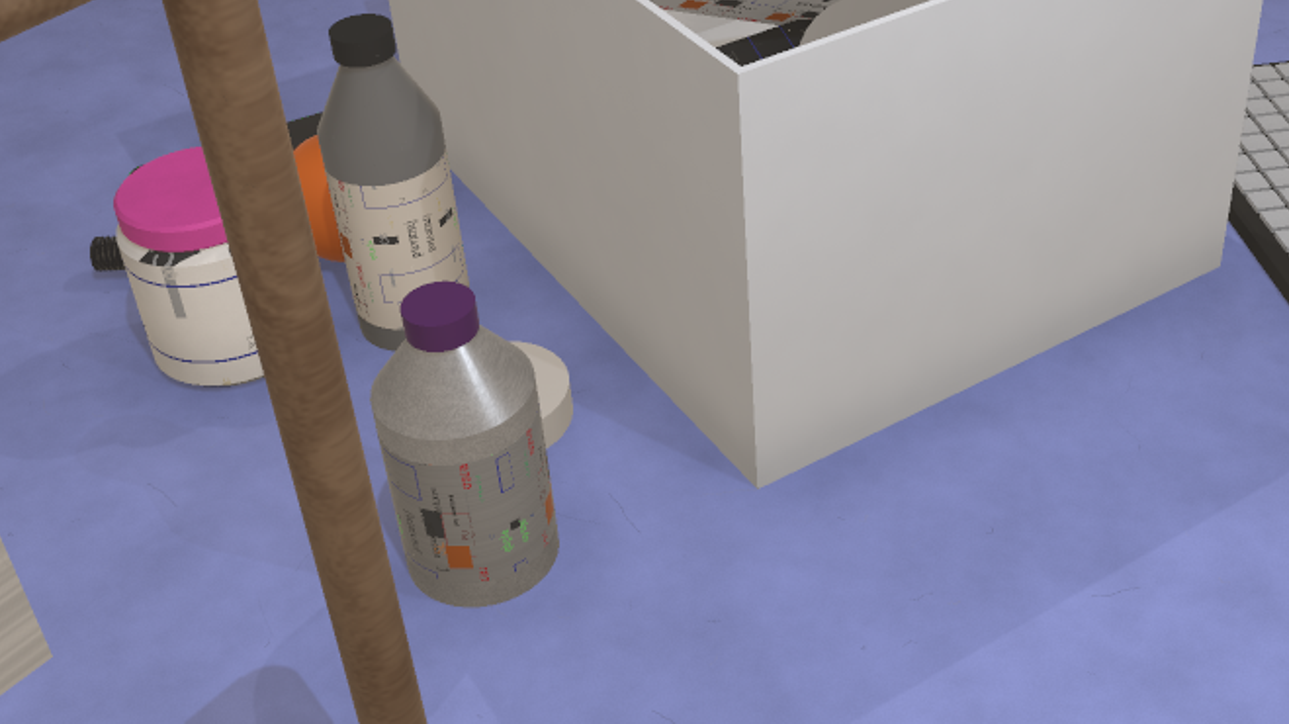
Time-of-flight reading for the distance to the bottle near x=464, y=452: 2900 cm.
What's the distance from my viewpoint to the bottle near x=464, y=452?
About 65.7 cm, going by the photo. Is 2900 cm a typo?
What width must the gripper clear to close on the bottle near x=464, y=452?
6.6 cm
